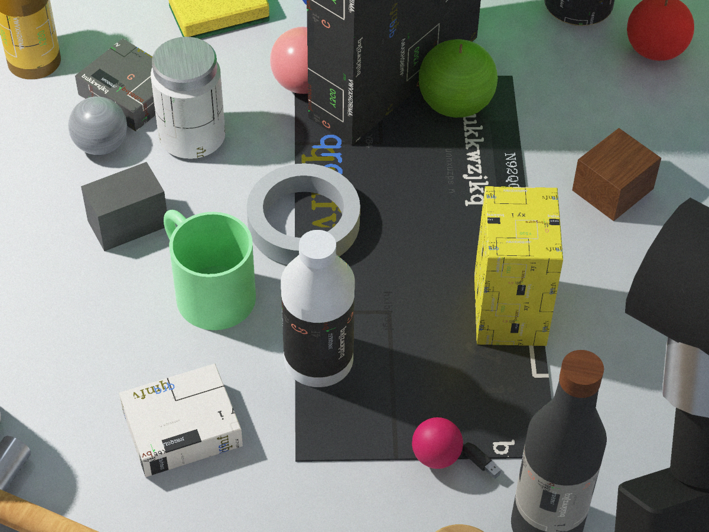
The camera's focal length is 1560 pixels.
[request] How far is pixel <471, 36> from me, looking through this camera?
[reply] 1.623 metres from the camera.
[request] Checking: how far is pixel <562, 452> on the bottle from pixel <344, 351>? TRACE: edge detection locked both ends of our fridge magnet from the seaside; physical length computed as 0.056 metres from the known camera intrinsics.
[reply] The distance is about 0.255 metres.
